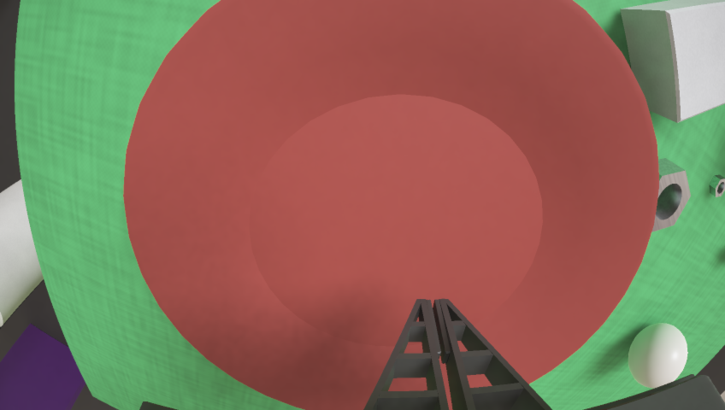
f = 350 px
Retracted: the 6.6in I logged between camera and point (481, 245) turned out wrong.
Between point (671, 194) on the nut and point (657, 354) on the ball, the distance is 3.7in.
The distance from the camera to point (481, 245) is 4.9in.
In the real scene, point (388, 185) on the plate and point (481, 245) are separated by 1.7in, point to point.
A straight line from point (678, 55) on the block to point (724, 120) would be 3.2in long.
